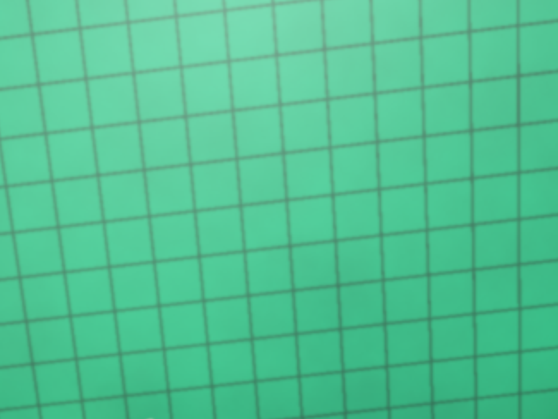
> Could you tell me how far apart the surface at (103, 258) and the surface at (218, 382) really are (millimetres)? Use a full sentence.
Going straight from the surface at (103, 258) to the surface at (218, 382) covers 80 mm.
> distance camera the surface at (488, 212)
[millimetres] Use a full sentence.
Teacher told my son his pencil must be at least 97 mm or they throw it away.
The surface at (488, 212) sits 284 mm from the camera.
